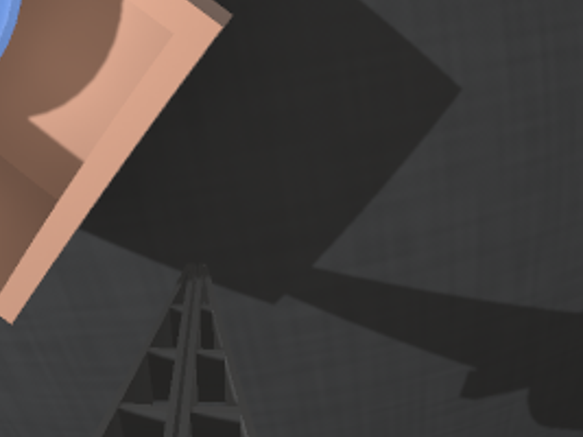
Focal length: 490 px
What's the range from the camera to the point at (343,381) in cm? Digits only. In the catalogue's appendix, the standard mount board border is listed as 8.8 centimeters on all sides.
20.4
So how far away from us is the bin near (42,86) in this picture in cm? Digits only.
13.9
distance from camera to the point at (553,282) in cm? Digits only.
19.4
